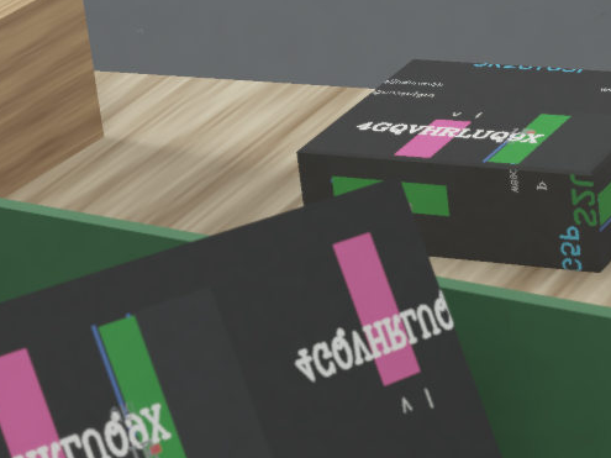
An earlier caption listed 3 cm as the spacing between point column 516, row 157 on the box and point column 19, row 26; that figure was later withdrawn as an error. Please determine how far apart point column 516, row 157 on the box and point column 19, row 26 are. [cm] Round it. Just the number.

18

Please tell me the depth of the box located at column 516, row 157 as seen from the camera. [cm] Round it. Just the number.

84

